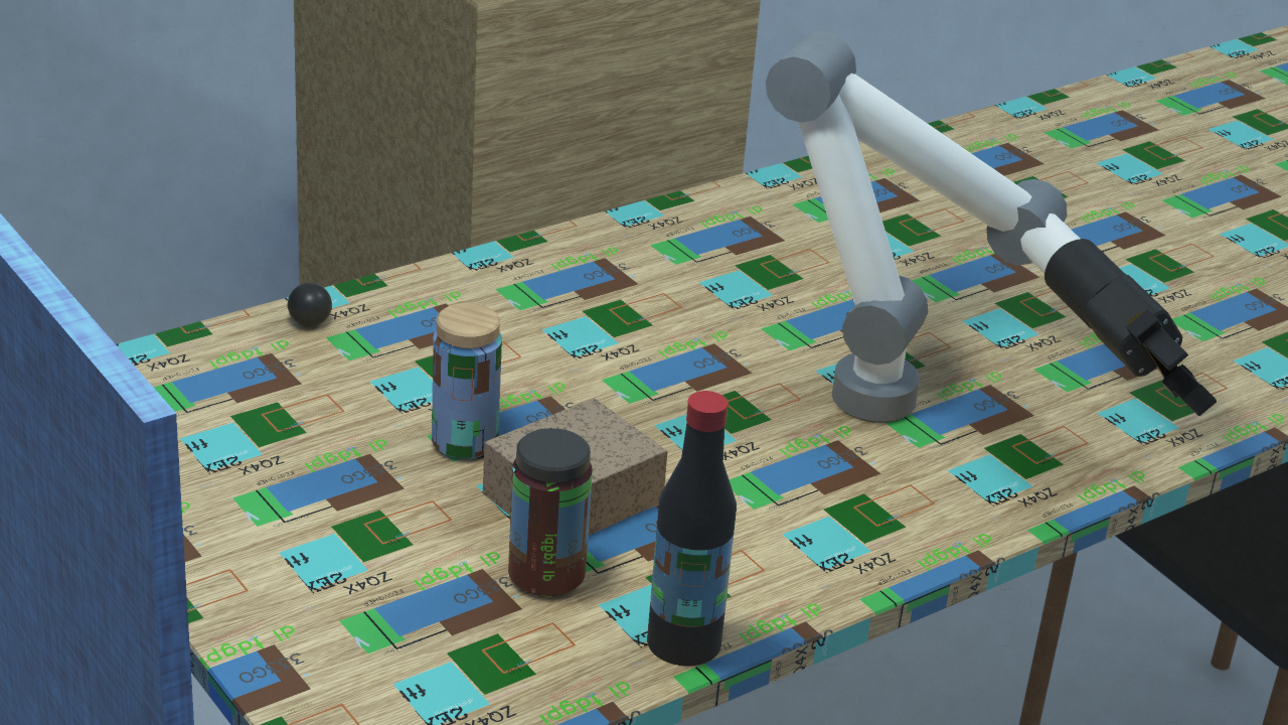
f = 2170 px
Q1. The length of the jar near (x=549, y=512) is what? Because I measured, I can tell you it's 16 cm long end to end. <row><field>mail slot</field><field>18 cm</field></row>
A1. From what you told me, 16 cm.

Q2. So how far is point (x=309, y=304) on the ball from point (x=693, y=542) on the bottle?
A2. 68 cm

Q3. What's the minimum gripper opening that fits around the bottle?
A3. 7 cm wide.

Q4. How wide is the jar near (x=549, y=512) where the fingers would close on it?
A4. 7 cm

